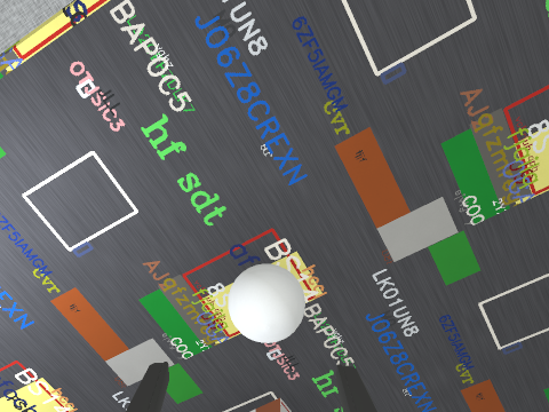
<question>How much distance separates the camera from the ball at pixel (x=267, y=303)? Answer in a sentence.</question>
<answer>Measured from the camera, the ball at pixel (x=267, y=303) is 21 centimetres away.</answer>
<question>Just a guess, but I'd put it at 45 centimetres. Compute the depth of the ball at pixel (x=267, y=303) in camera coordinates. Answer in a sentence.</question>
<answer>Measured from the camera, the ball at pixel (x=267, y=303) is 21 centimetres away.</answer>
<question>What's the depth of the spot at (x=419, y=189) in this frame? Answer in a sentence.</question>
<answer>Seen from the camera, the spot at (x=419, y=189) lies at a depth of 23 centimetres.</answer>
